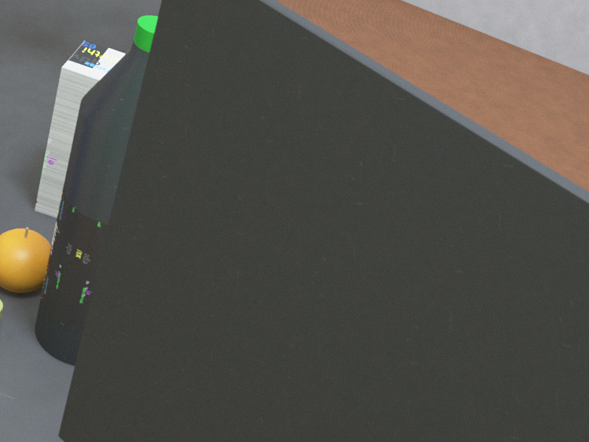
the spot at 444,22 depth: 425.3 cm
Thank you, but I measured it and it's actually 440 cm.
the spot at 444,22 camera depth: 440 cm
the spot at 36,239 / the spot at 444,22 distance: 360.5 cm
